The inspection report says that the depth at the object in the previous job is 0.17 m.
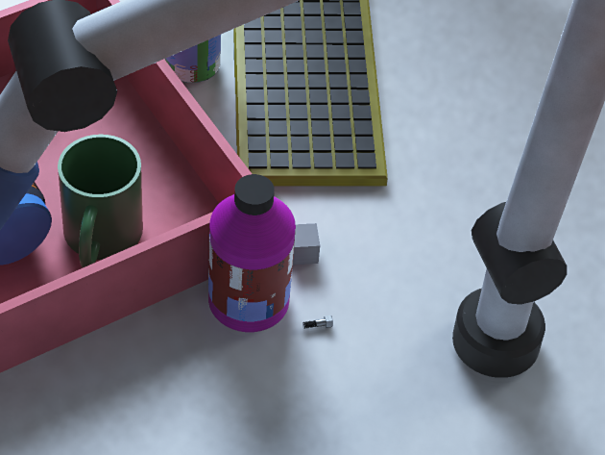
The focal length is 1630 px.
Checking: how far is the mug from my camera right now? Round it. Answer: 1.3 m
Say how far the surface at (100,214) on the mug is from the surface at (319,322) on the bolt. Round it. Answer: 0.2 m
